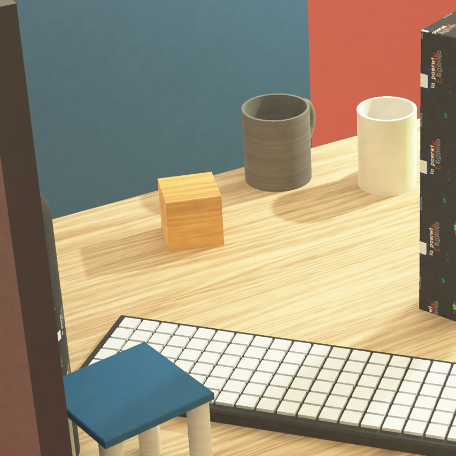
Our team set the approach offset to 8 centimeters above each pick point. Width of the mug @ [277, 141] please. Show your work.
Distance from the camera ~ 177.3 cm
Edge pixels: (243, 142), (310, 142)
Span in the image = 310 - 243 = 67 px
Focal length ~ 1580 px
Actual span = distance from the camera * span in the image / focal length = 177.3 * 67 / 1580 = 7.5 cm
